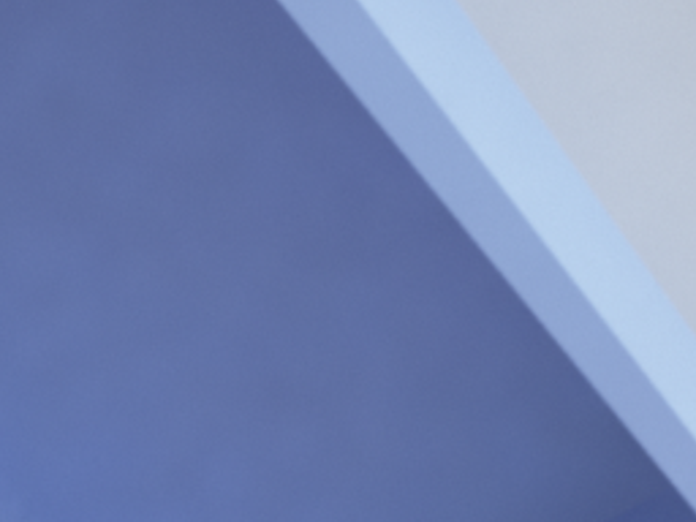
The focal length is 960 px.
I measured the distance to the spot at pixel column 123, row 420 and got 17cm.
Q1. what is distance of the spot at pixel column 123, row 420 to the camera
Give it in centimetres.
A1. The camera is 17cm from the spot at pixel column 123, row 420.

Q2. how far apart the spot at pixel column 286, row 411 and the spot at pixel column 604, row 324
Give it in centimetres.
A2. 8.9cm

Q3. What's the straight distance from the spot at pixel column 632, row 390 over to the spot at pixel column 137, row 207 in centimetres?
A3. I get 8.6cm.

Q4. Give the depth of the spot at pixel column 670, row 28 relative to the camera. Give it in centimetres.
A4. The camera is 13.6cm from the spot at pixel column 670, row 28.

